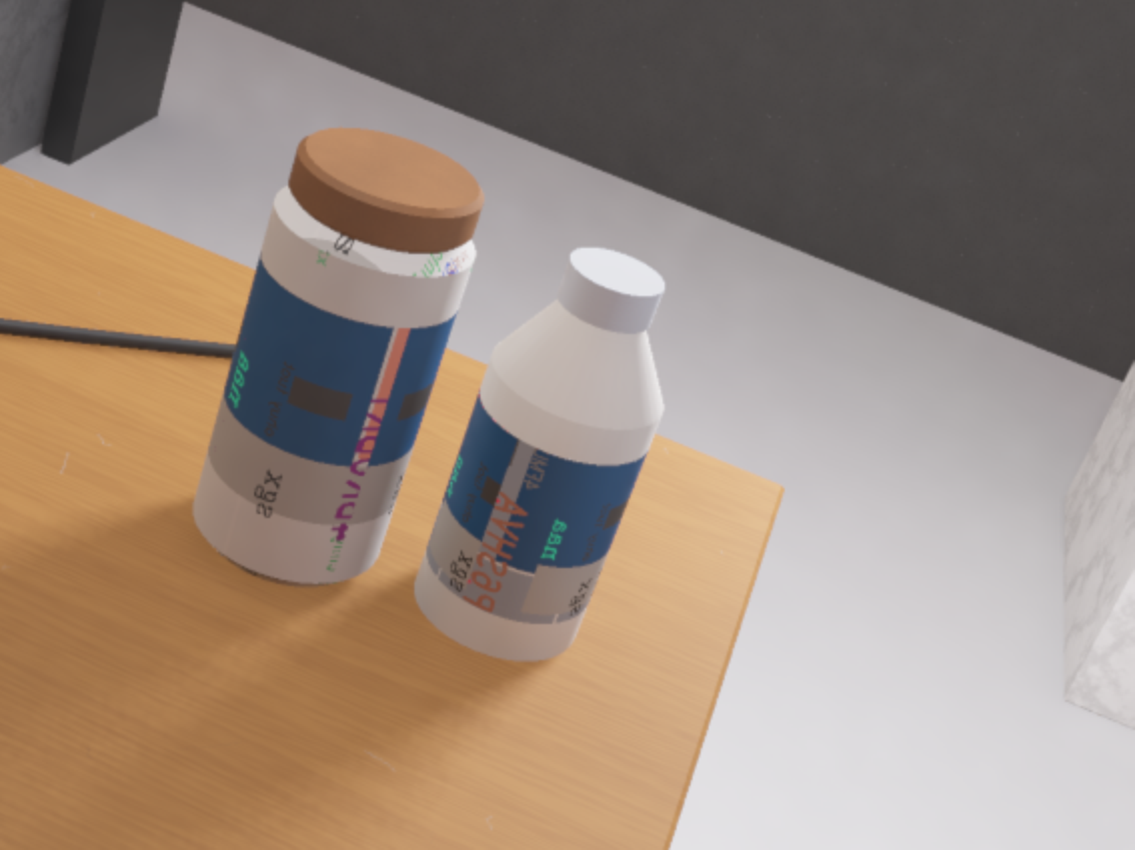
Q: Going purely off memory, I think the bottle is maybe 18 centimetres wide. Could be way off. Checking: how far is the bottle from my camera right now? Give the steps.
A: Physical size ≈ 5.4 cm
Opposite edges: (469, 423), (634, 483)
Size in the image = √((634 - 469)² + (483 - 423)²) = 176 px
Focal length ≈ 1870 px
Distance from the camera = focal length · physical size / size in the image = 1870 · 5.4 / 176 = 57.4 cm
